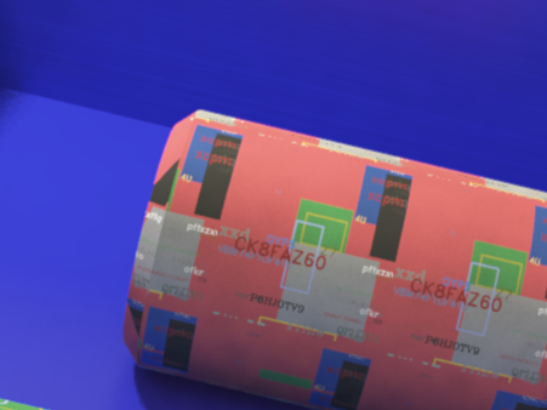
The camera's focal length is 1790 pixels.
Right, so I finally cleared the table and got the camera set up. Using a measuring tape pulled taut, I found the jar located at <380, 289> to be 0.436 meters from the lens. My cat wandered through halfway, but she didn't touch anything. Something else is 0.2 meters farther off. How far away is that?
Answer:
0.636 meters.
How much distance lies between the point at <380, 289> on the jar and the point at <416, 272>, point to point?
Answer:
0.01 meters.
